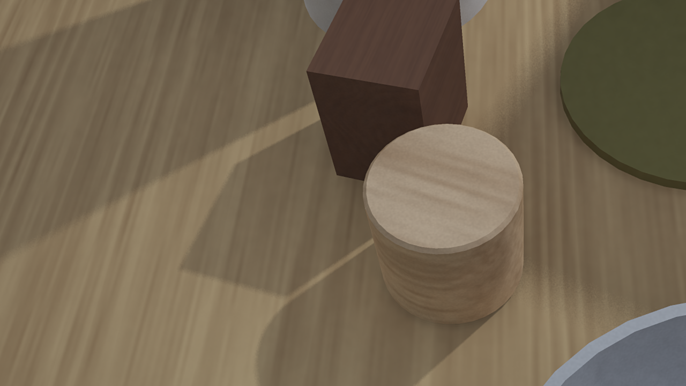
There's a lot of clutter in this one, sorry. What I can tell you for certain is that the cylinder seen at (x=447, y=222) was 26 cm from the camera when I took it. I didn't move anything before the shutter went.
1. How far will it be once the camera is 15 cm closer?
11 cm.
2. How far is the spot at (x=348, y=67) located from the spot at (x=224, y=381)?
11.4 cm.
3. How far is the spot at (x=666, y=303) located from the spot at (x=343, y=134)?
12.4 cm.
